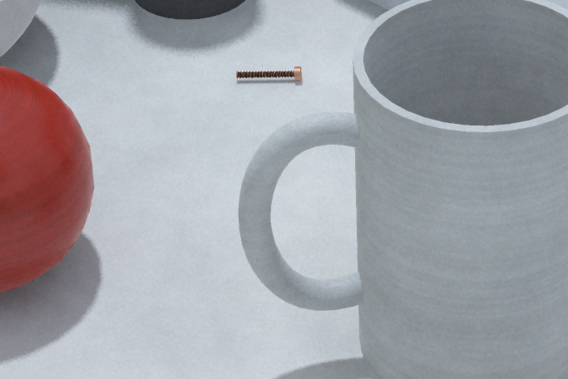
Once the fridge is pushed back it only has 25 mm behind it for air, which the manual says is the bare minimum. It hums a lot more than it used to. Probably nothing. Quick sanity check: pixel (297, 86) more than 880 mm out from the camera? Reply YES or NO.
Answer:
NO
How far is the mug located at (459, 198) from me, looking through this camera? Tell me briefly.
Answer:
The mug located at (459, 198) has a depth from the camera of 568 mm.
